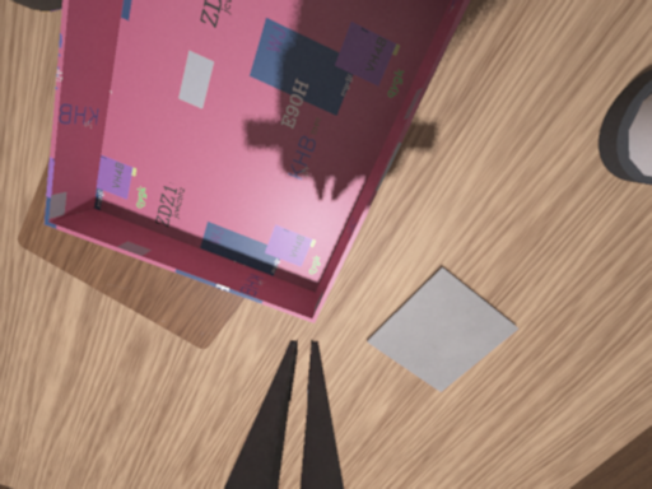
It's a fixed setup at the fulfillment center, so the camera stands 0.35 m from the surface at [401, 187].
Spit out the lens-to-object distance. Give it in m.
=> 0.35 m from the camera.
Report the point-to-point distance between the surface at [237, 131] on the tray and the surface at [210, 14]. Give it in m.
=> It comes to 0.11 m.
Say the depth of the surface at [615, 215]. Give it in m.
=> That's 0.36 m.
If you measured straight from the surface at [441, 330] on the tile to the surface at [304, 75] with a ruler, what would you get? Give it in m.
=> Straight line: 0.36 m.
